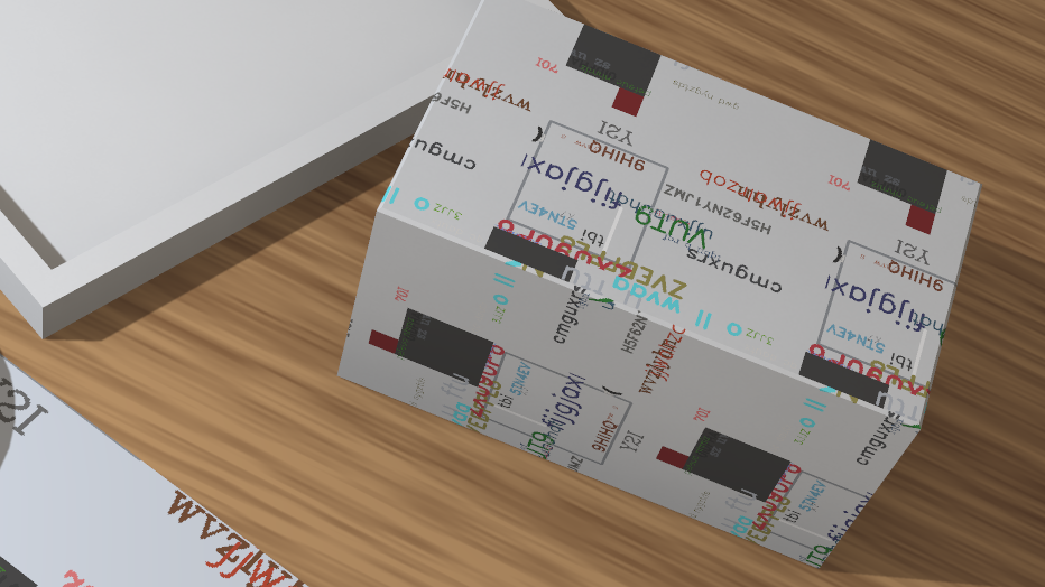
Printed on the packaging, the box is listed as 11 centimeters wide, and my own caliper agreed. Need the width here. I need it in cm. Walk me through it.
Actual size = 11.0 cm (as stated)
There's nothing to calculate: the width is 11.0 cm.
